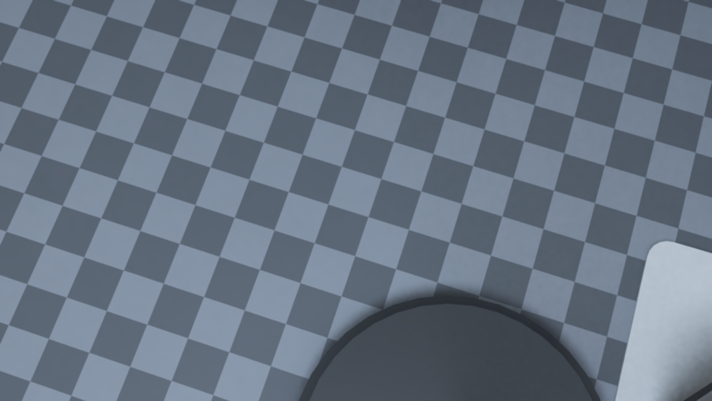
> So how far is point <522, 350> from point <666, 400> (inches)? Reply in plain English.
3 in
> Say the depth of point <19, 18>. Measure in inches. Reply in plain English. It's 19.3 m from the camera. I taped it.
Roughly 19.3 in. The 19.3 m figure must have the wrong number or unit.
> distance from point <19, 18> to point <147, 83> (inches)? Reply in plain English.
The distance is about 3.4 in.
